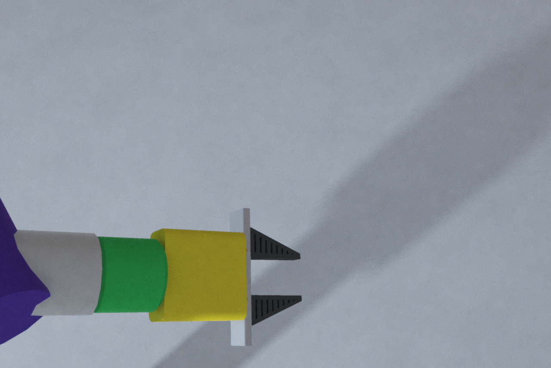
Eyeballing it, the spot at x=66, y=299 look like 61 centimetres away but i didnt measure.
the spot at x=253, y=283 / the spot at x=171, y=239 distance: 32 centimetres
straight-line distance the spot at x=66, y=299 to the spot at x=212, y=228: 38 centimetres
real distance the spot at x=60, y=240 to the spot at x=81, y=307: 4 centimetres
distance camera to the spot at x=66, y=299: 39 centimetres
